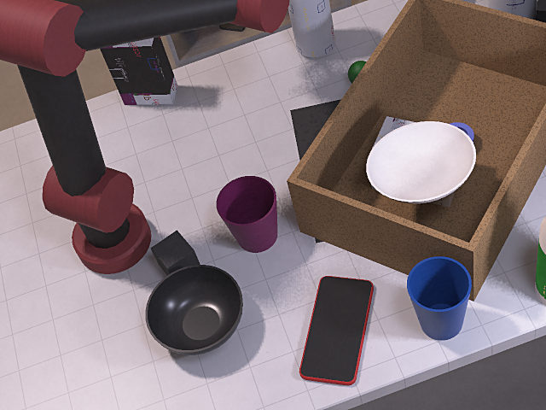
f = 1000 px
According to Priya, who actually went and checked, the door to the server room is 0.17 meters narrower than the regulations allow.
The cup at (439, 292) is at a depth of 1.27 meters.
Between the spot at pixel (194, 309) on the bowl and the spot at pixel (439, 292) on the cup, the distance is 0.33 meters.
